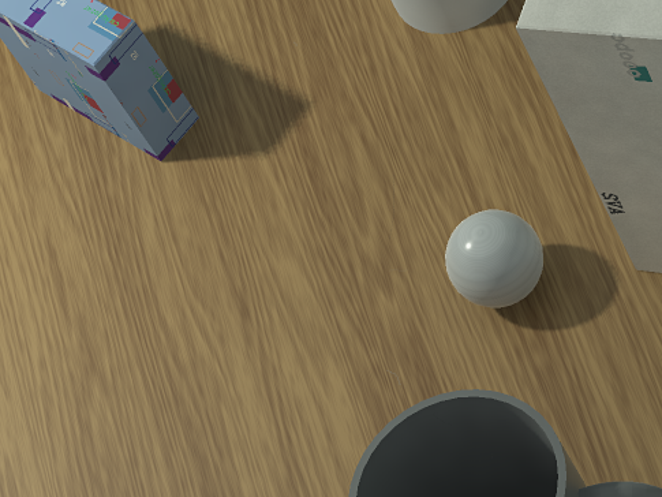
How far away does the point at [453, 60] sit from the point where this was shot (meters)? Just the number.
1.247
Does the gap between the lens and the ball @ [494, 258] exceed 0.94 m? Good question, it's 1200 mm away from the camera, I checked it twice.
yes
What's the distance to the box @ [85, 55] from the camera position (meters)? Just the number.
1.286
